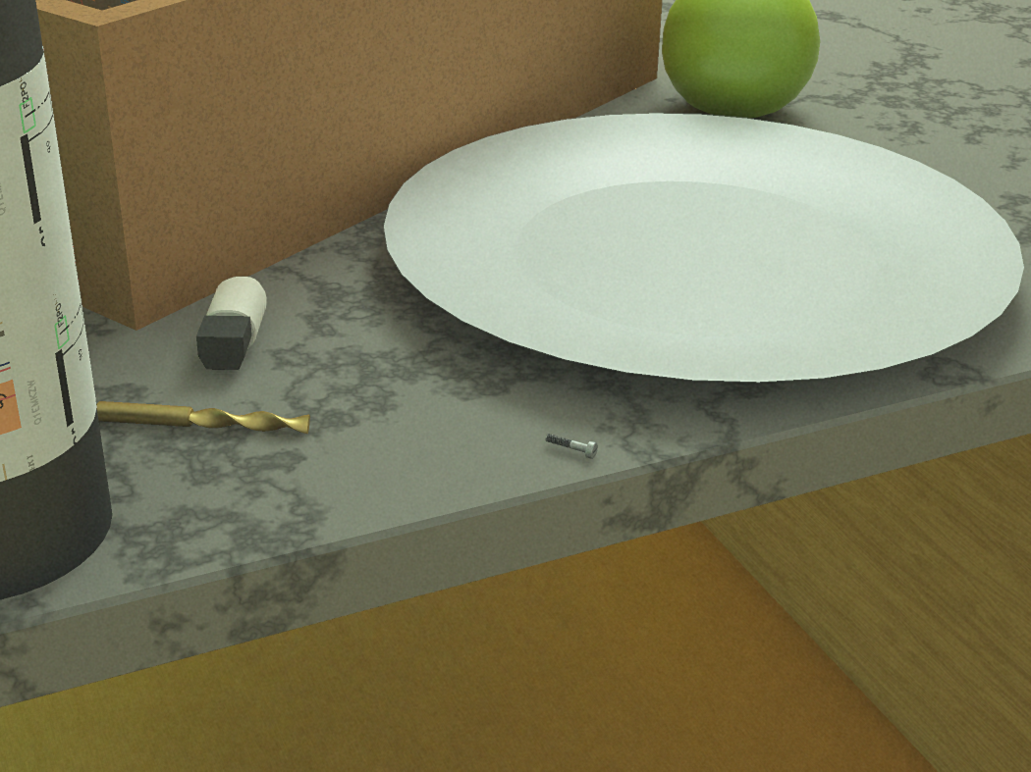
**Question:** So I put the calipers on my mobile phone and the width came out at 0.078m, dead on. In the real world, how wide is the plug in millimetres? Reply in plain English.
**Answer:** Something like 20 millimetres.

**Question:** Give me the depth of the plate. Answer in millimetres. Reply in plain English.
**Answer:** Around 635 millimetres.

